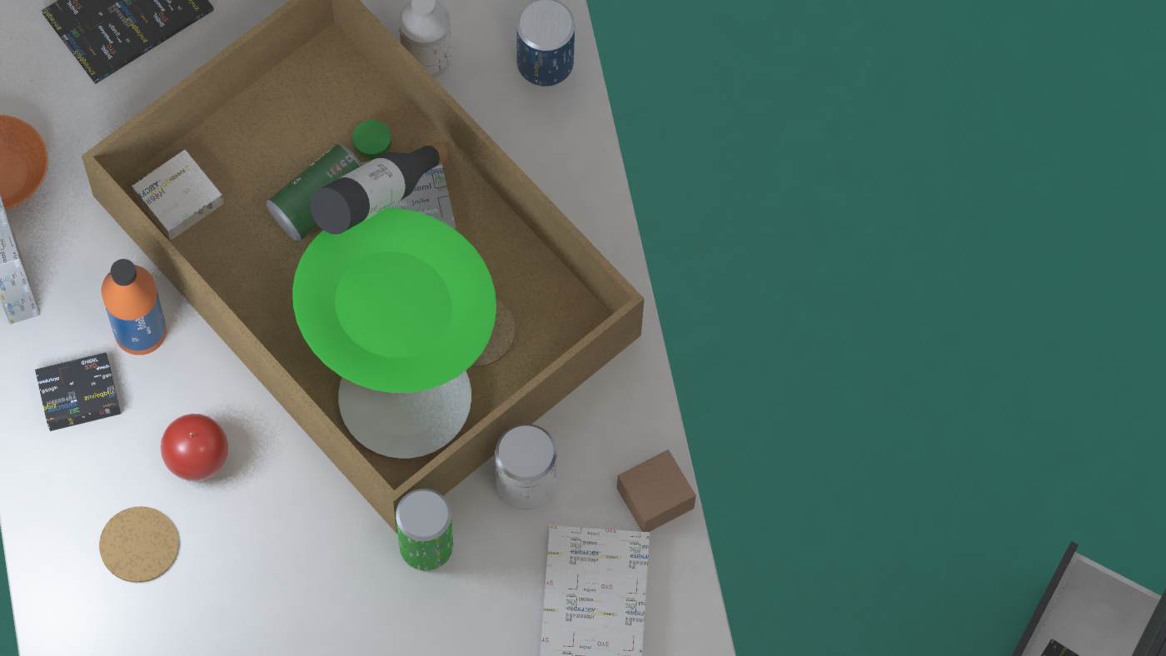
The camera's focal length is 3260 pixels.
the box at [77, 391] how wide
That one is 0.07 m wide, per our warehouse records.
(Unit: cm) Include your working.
Real size = 7.0 cm, as given
There's nothing to calculate: the width is 7.0 cm.
